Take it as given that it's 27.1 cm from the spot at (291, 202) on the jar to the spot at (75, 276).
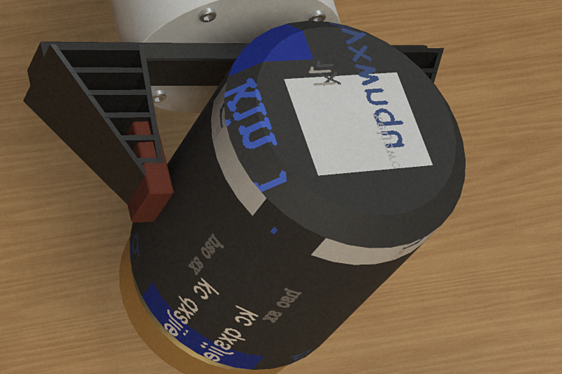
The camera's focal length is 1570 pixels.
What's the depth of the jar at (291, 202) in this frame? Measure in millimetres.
378 mm.
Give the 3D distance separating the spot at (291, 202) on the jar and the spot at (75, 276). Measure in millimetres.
Straight line: 271 mm.
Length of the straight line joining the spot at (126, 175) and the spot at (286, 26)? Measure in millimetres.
58 mm
